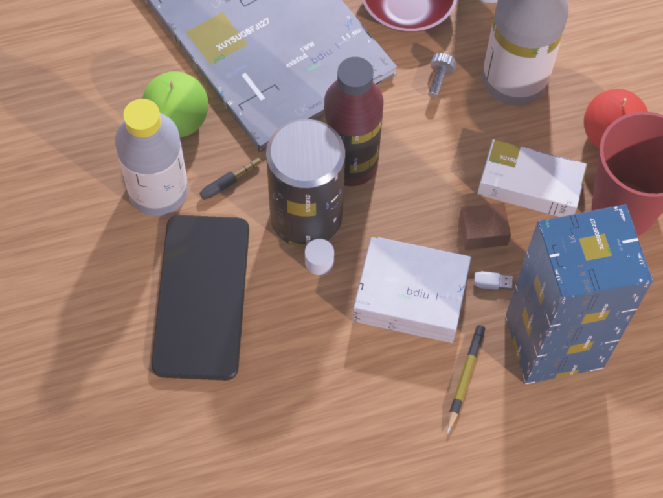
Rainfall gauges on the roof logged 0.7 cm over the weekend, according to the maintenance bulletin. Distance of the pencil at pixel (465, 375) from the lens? About 112.5 cm.
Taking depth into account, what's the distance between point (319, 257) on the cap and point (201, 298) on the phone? About 11 cm apart.
